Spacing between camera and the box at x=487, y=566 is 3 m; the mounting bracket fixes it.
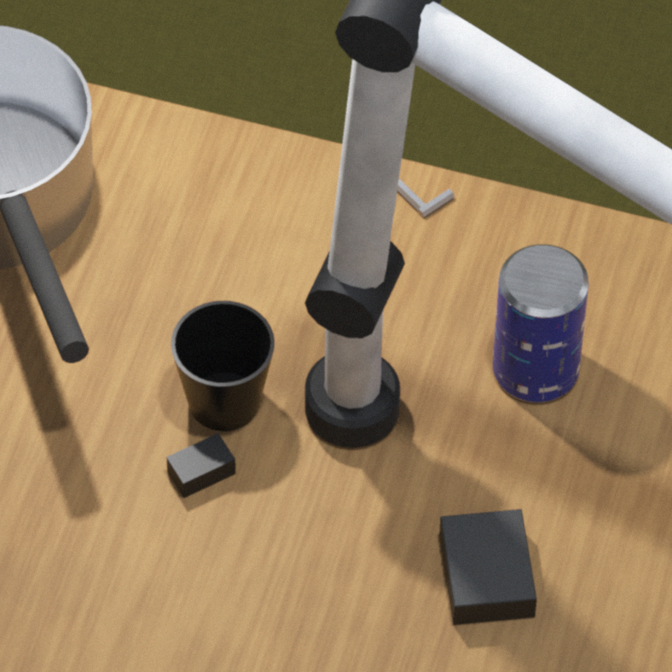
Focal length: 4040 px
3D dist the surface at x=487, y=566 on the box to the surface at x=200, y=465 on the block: 0.2 m
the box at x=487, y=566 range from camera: 3 m
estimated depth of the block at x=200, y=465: 3.1 m
